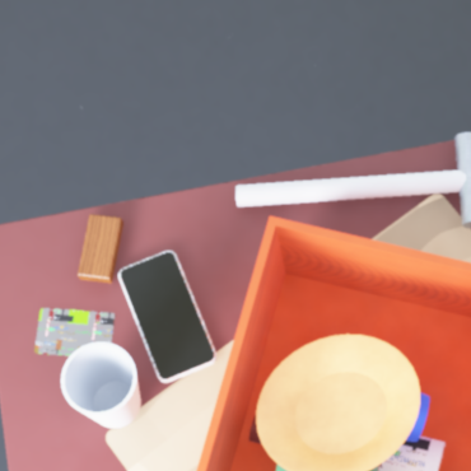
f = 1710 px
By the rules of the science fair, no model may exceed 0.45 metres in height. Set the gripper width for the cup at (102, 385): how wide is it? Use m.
0.09 metres
